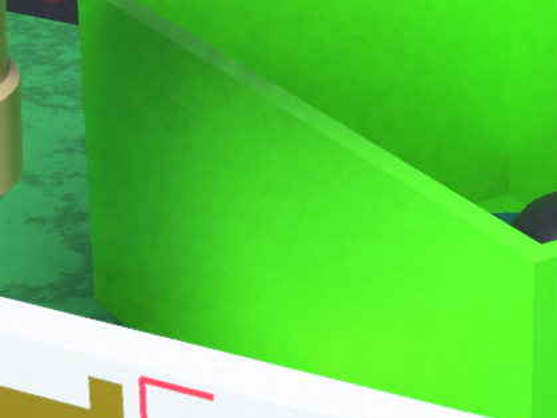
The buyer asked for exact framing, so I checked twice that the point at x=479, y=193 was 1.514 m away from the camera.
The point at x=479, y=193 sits 1.514 m from the camera.
